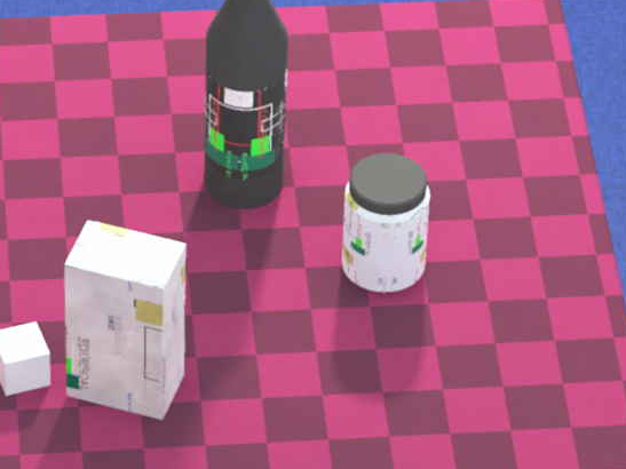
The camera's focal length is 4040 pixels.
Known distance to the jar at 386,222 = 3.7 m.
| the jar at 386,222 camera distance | 3.7 m |
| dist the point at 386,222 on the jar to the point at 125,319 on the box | 0.28 m |
